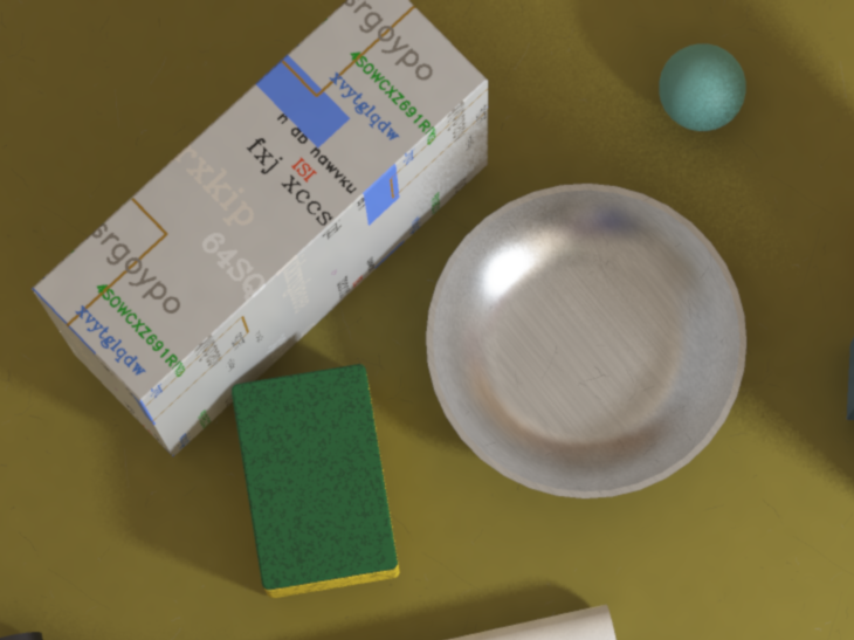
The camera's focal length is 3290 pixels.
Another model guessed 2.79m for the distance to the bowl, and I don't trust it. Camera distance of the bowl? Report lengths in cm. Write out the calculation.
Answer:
Actual size ≈ 14.3 cm
Edge pixels: (474, 229), (698, 453)
Size in pixels = sqrt((698 - 474)^2 + (453 - 229)^2) = 317 px
Depth = focal length * actual size / size in pixels = 3290 * 14.3 / 317 = 148.4 cm
